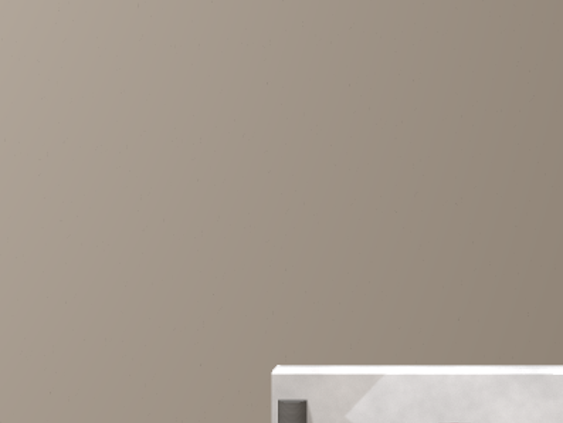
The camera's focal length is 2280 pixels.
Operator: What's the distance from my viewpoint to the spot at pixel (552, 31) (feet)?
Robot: about 18.3 ft
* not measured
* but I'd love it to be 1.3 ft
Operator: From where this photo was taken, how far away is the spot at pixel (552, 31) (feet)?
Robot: about 18.3 ft
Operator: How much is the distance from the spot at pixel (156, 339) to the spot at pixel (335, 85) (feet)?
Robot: about 2.4 ft
